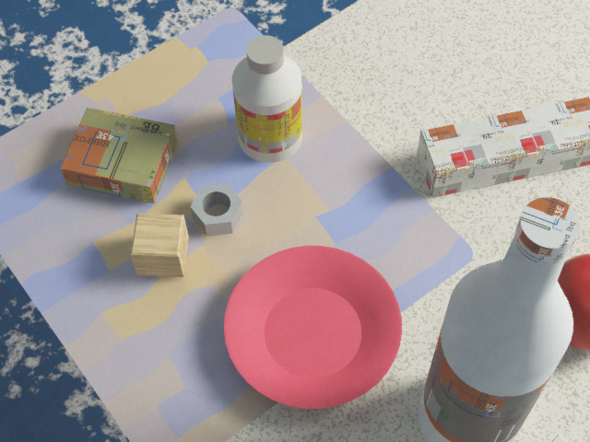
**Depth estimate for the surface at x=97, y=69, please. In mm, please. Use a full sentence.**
The range from the camera to the surface at x=97, y=69 is 2008 millimeters.

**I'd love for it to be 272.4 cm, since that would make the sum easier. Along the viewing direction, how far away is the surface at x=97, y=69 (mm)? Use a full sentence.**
The camera sees the surface at x=97, y=69 at a depth of 2008 millimeters.

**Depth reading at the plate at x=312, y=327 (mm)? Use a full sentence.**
Seen from the camera, the plate at x=312, y=327 lies at a depth of 789 millimeters.

